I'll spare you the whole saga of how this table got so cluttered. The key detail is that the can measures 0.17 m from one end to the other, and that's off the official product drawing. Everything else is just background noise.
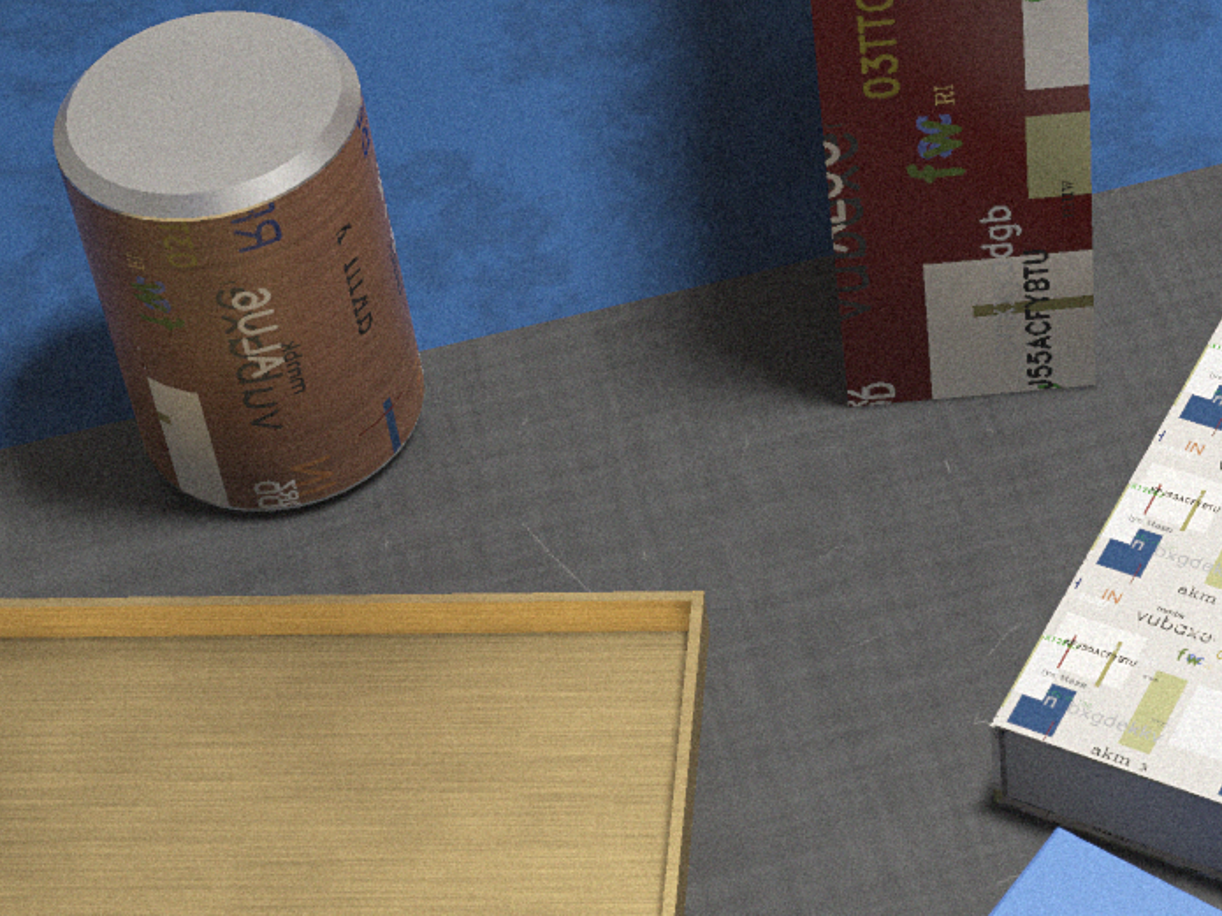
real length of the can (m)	0.17
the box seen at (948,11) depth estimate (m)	1.07
